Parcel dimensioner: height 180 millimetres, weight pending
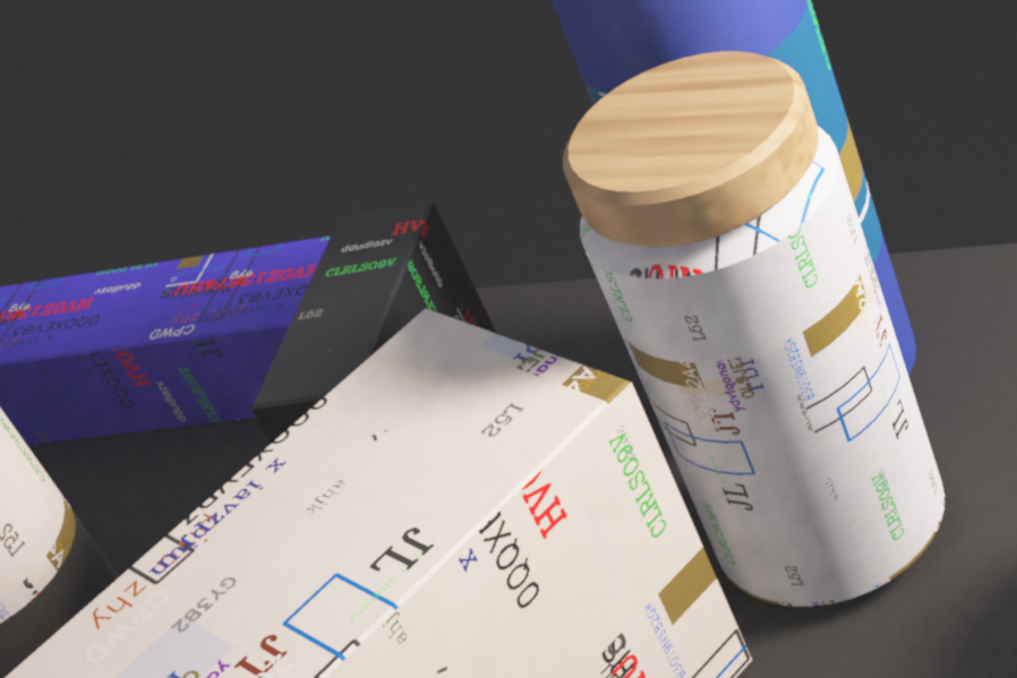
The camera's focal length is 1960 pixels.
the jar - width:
58 millimetres.
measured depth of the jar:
425 millimetres.
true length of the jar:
136 millimetres.
